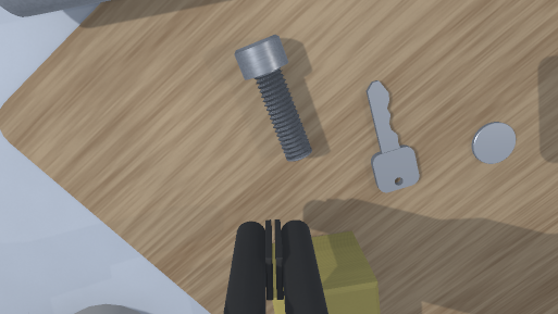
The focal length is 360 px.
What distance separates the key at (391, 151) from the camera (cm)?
15.8 cm.
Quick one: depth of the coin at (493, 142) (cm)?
16.1 cm.
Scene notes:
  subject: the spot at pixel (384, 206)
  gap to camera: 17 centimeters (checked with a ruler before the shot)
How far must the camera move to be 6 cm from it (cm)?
11 cm.
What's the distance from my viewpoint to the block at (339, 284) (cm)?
13.7 cm.
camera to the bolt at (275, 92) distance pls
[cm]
13.6 cm.
